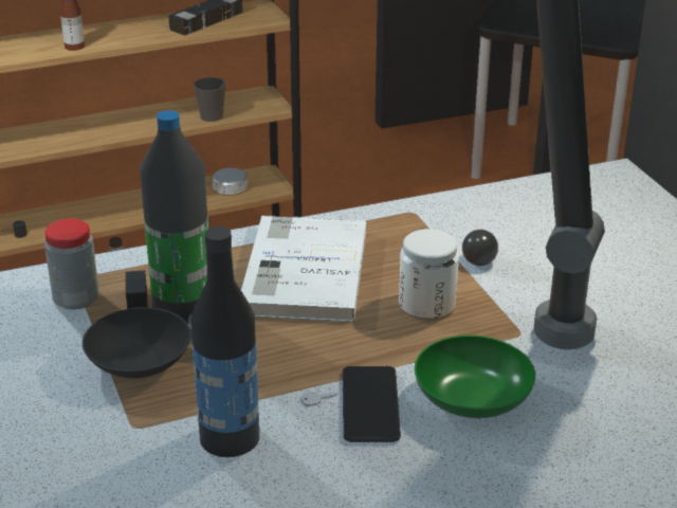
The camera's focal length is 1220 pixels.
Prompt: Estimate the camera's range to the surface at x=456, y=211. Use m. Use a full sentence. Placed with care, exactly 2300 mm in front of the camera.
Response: The z-distance from the camera to the surface at x=456, y=211 is 2.3 m.

